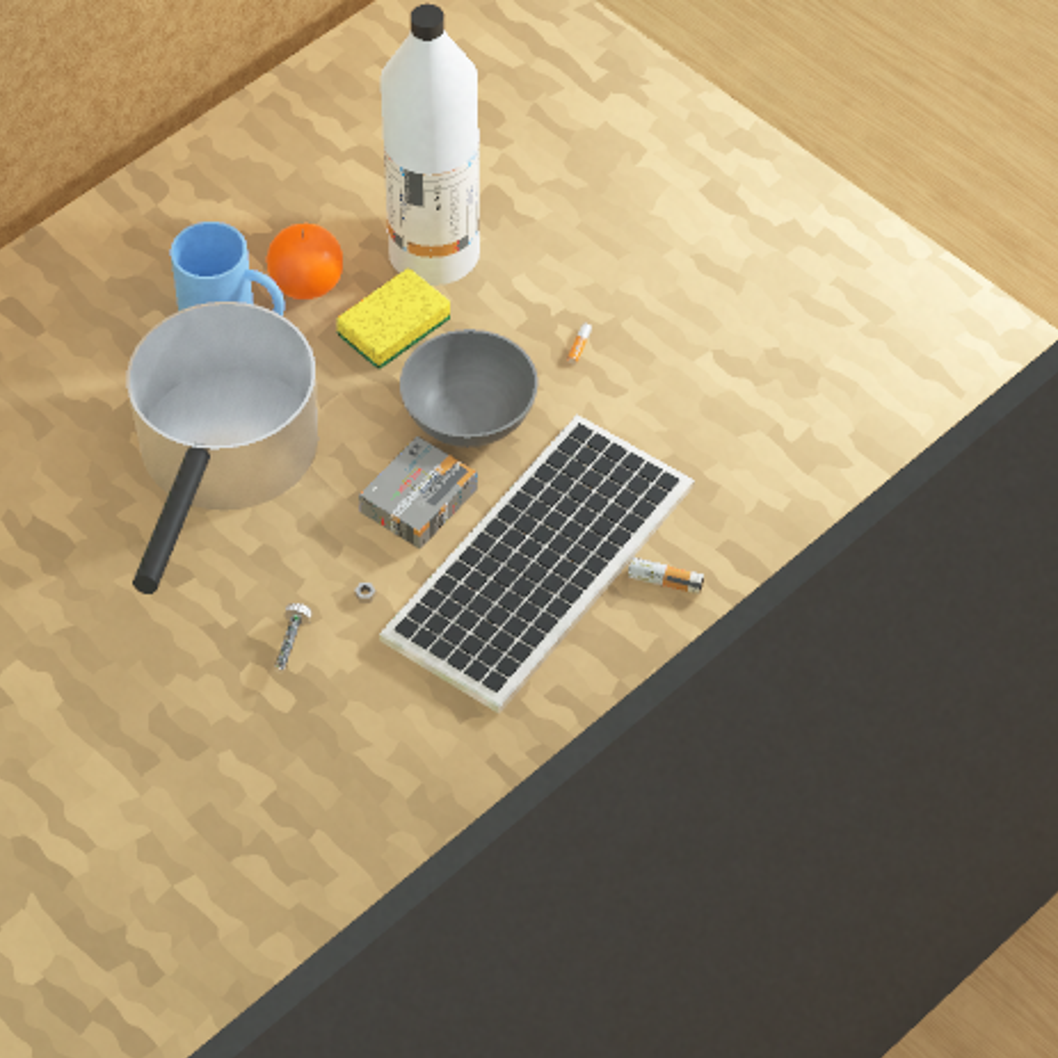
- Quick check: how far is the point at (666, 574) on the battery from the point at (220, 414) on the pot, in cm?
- 45 cm
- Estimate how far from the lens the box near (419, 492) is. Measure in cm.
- 260 cm
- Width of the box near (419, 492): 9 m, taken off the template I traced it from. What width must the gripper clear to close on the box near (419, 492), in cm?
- About 9 cm, going by the photo. Is 9 m a typo?
